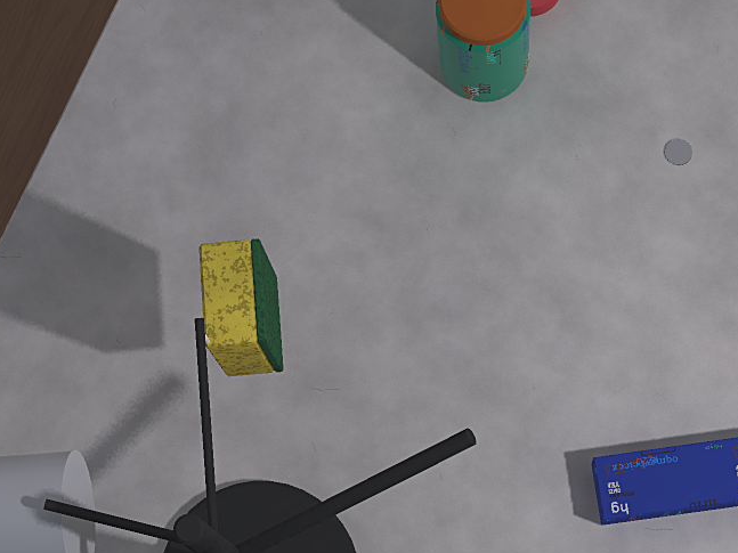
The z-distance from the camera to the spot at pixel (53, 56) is 2.3 meters.
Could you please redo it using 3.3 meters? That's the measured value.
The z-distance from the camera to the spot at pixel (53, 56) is 3.3 meters.
